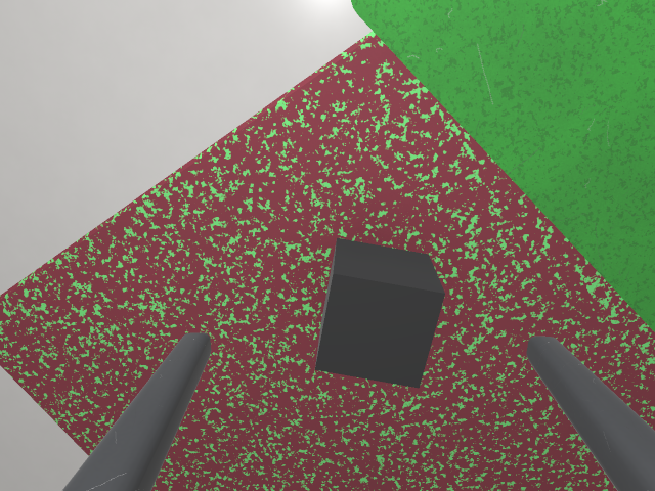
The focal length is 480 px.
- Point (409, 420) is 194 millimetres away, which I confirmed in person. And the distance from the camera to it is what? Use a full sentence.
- Point (409, 420) sits 194 millimetres from the camera.
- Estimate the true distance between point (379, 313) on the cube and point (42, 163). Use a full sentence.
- As the crow flies, point (379, 313) on the cube to point (42, 163) is 675 millimetres.
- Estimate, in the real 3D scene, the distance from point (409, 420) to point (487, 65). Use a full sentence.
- The direct distance between point (409, 420) and point (487, 65) works out to 135 millimetres.
